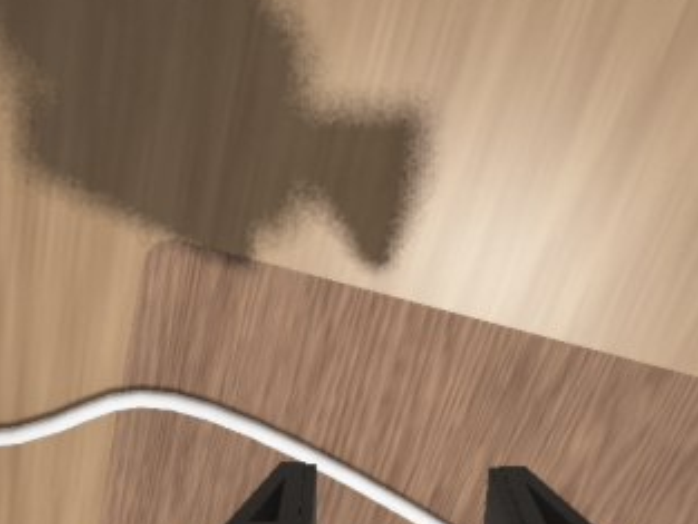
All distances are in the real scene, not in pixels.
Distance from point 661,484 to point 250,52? The distance is about 0.185 m.
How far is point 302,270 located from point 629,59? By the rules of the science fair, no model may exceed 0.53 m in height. My estimate is 0.104 m.
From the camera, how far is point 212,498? Estimated at 0.205 m.
